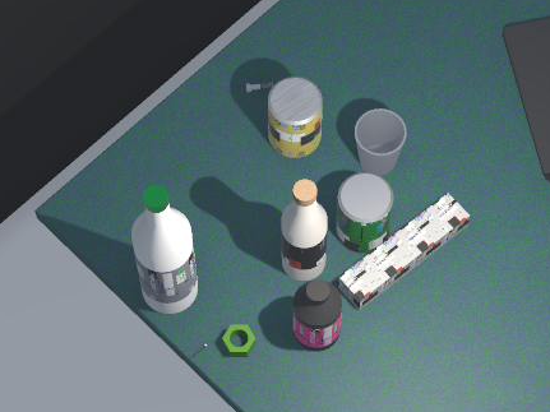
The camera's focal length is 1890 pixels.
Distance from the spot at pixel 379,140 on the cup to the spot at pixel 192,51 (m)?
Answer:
Estimated: 0.82 m.
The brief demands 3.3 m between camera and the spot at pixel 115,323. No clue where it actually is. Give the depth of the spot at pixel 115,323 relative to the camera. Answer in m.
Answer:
Roughly 3.2 m.
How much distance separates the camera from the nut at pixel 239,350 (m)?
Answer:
Maybe 2.5 m.
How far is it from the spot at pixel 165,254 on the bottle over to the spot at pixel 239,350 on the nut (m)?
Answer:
~0.21 m
